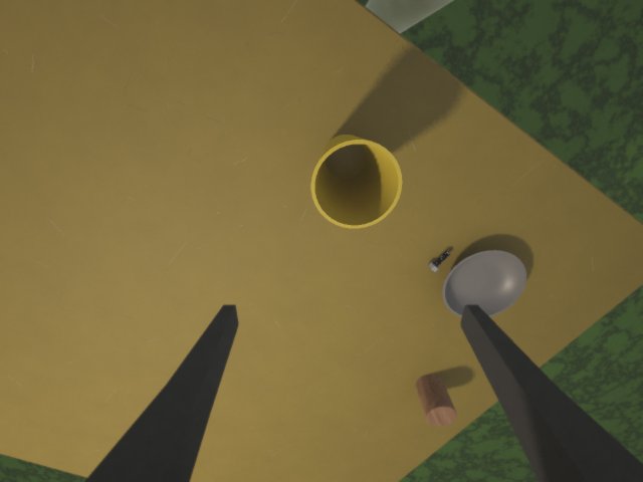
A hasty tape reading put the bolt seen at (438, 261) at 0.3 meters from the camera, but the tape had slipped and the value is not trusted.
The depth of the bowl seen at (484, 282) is 0.43 meters.
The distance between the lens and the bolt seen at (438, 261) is 0.41 meters.
